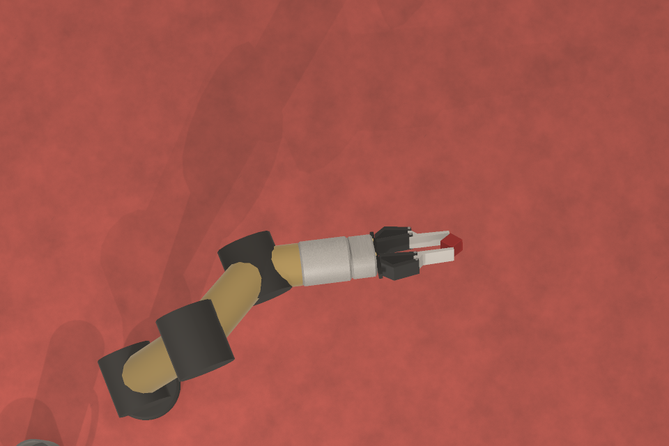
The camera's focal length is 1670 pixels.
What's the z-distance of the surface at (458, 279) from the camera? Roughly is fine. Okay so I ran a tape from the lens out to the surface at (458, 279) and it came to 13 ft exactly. 13 ft
